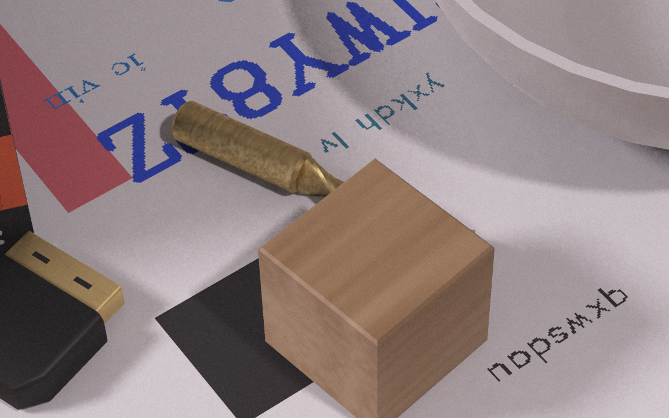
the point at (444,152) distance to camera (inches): 18
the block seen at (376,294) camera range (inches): 15.3
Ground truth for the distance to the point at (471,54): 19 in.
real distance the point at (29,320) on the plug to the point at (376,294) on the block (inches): 3.2
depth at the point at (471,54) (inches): 19
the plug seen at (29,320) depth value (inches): 16.5
